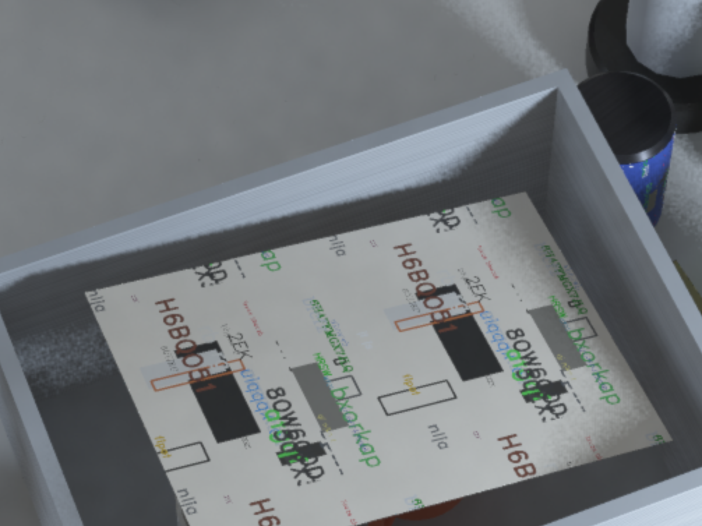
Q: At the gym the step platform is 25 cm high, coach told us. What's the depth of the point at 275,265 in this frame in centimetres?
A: about 172 cm
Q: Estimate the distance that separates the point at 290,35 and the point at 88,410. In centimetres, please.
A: about 33 cm
